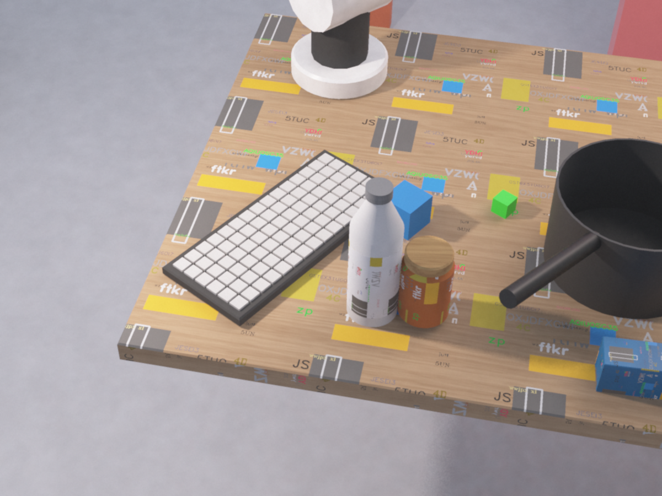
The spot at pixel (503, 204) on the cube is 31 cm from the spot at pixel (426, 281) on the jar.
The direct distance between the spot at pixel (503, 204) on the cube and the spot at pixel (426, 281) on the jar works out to 31 cm.
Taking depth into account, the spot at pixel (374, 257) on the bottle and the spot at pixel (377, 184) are 11 cm apart.
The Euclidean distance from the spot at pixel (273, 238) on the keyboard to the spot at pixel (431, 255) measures 30 cm.
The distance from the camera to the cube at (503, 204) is 179 cm.
